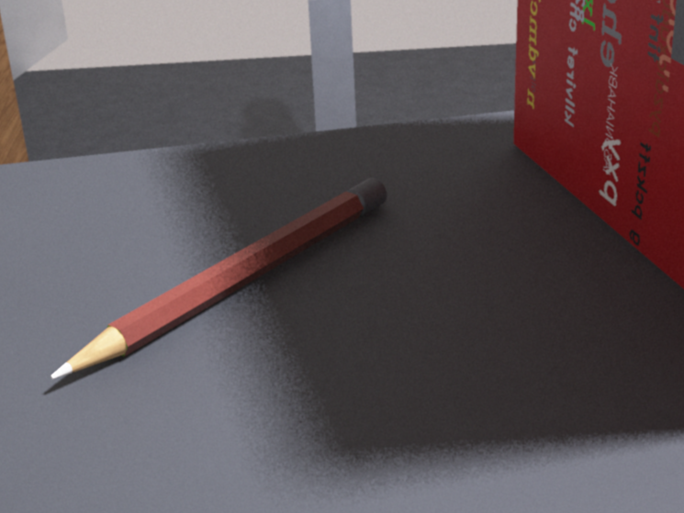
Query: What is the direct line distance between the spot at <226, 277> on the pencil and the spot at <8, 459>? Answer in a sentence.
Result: It's about 7.6 cm.
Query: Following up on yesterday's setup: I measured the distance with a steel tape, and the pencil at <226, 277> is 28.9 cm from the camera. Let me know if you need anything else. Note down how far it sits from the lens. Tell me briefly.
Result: 28.9 cm.
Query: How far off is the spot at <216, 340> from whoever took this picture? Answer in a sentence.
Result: The depth is 27.5 cm.
